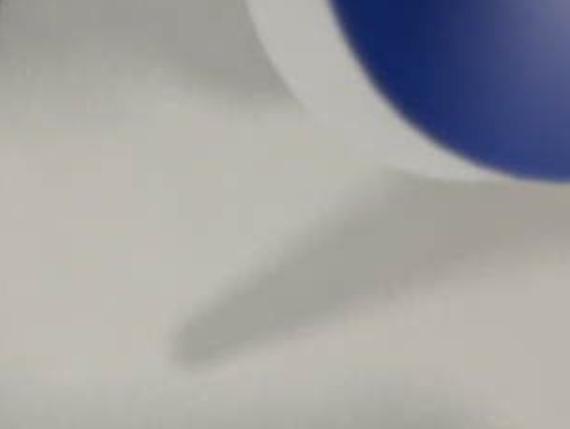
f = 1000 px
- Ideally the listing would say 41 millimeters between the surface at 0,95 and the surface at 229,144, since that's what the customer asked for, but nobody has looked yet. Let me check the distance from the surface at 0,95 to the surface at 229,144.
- Roughly 36 millimeters.
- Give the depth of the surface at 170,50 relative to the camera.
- 151 millimeters or so.
